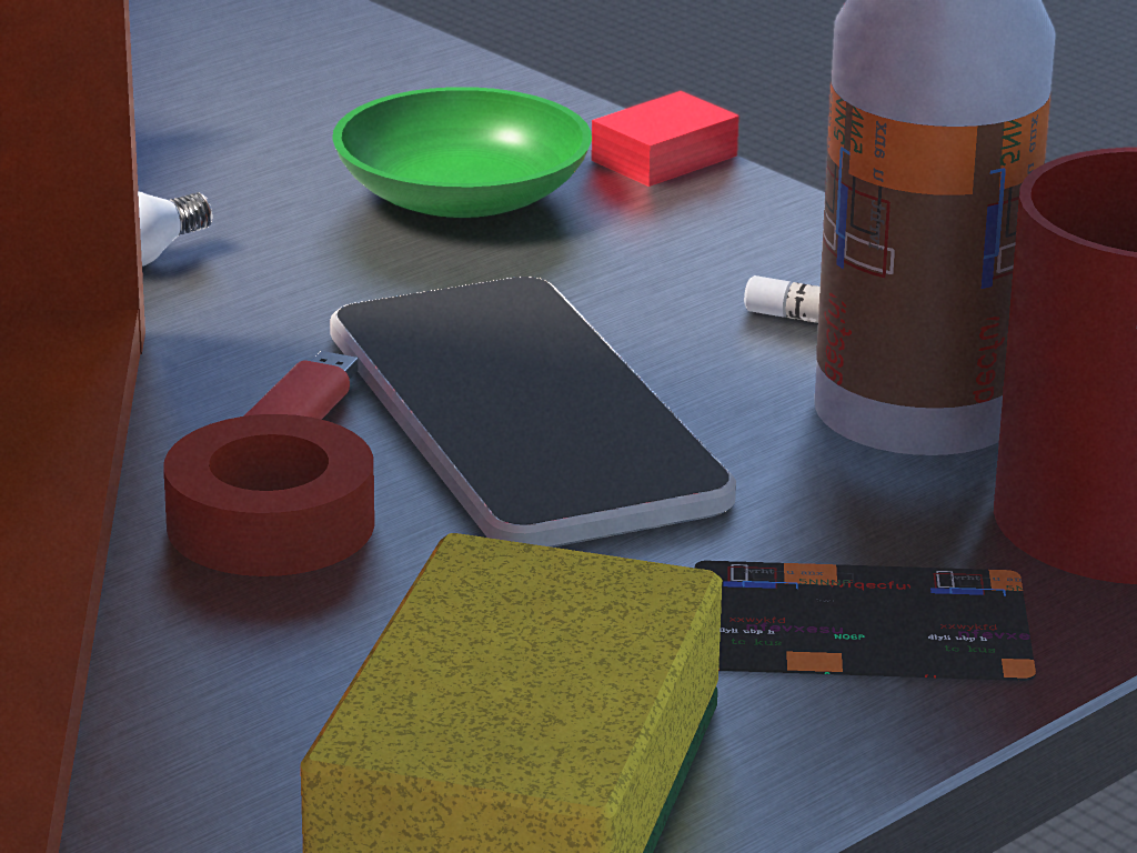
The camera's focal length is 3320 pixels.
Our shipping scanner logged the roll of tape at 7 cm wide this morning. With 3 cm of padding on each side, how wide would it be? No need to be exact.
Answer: 13 cm
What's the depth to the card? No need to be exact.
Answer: 109 cm
